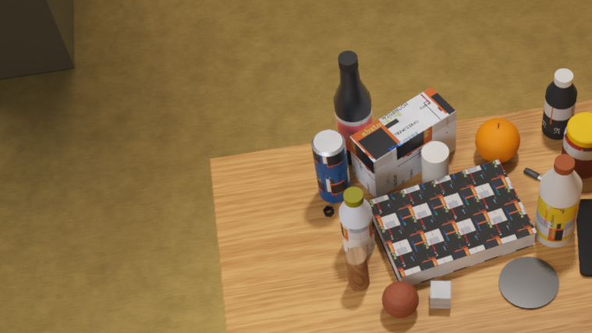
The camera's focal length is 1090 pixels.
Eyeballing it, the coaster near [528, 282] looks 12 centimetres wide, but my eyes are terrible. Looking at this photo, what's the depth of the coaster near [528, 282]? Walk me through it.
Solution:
Real size ≈ 9.3 cm
Edge pixels: (498, 283), (558, 283)
Apparent size = 558 - 498 = 60 px
Depth = focal length × real size / apparent size = 1090 × 9.3 / 60 = 168.9 cm
